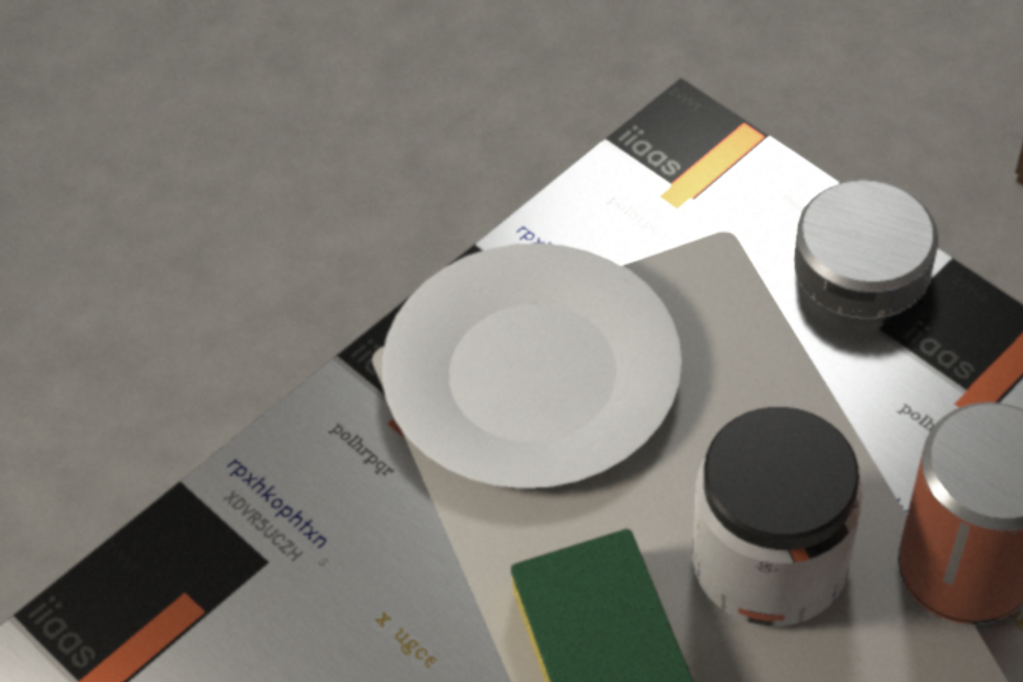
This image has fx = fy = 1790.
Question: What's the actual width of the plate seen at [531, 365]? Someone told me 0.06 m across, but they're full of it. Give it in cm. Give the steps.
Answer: Depth ≈ 103.4 cm
Edge pixels: (382, 374), (681, 355)
Size in pixels = sqrt((681 - 382)^2 + (374 - 355)^2) = 300 px
Real size = depth * size in pixels / focal length = 103.4 * 300 / 1790 = 17.3 cm
